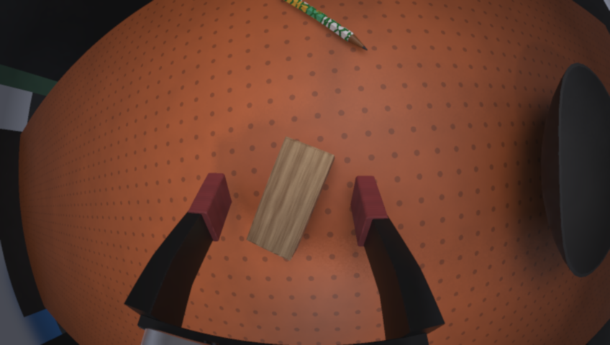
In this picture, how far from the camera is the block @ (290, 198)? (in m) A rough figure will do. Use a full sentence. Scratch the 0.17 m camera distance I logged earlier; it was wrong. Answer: The z-distance from the camera to the block @ (290, 198) is 0.12 m.
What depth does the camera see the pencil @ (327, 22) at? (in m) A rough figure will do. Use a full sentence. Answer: The depth of the pencil @ (327, 22) is 0.14 m.
